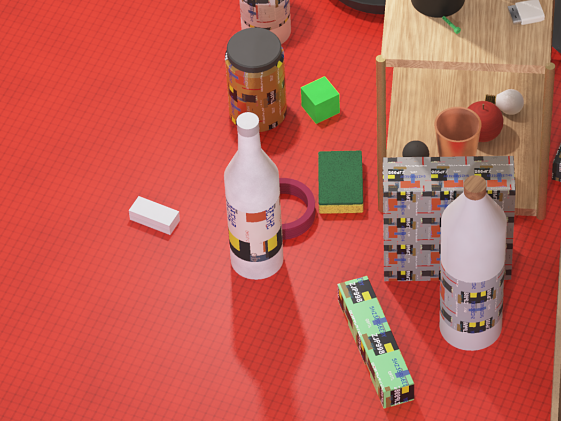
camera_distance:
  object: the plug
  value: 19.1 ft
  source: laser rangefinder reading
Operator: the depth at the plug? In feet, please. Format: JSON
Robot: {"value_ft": 19.1}
